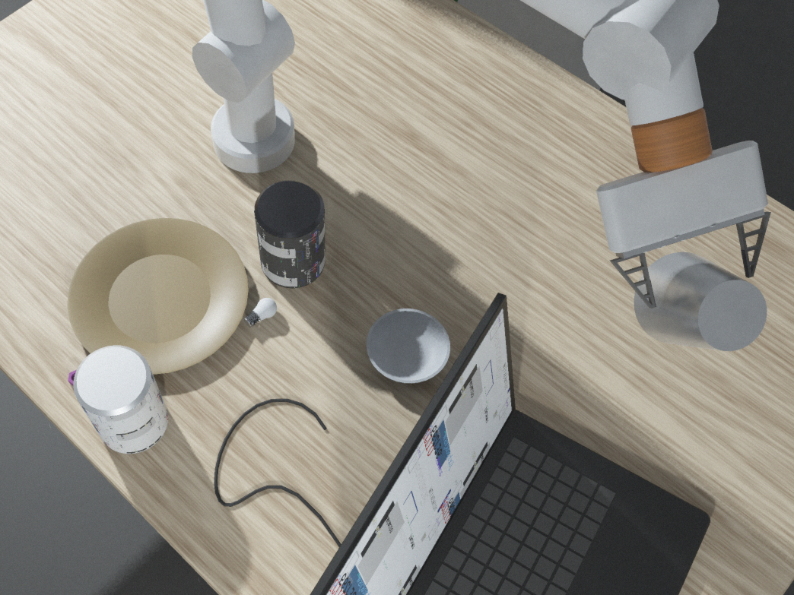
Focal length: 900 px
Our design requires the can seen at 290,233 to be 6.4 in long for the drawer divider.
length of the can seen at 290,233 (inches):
4.8
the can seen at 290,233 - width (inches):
2.8
